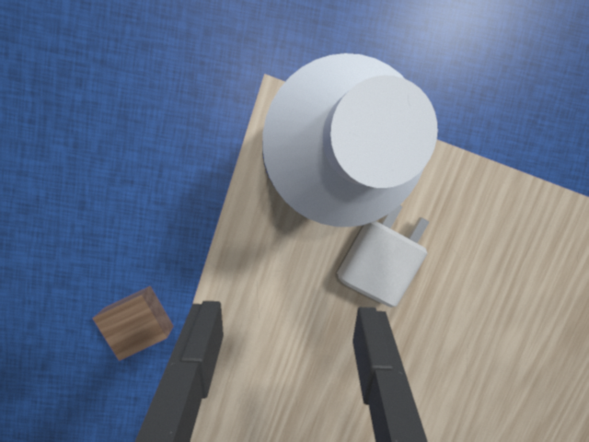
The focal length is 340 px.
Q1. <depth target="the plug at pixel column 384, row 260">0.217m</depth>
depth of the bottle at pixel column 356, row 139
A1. Along the camera's viewing axis, the bottle at pixel column 356, row 139 is 0.09m out.

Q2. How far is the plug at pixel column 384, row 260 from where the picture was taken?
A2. The range from the camera to the plug at pixel column 384, row 260 is 0.217m.

